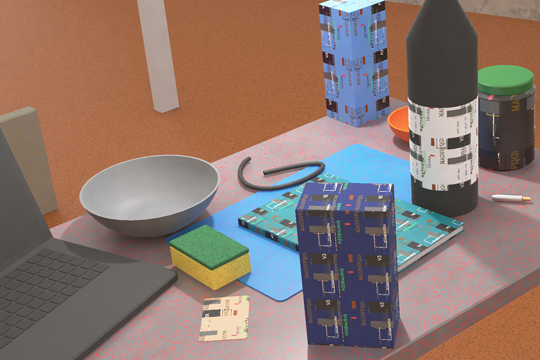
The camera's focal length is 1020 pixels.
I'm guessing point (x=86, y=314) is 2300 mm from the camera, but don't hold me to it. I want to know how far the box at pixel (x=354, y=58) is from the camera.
I'd estimate 1559 mm.
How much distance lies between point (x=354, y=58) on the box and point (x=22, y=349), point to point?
That's roughly 697 mm.
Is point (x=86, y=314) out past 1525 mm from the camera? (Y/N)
N
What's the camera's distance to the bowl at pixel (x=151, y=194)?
The bowl at pixel (x=151, y=194) sits about 1440 mm away.
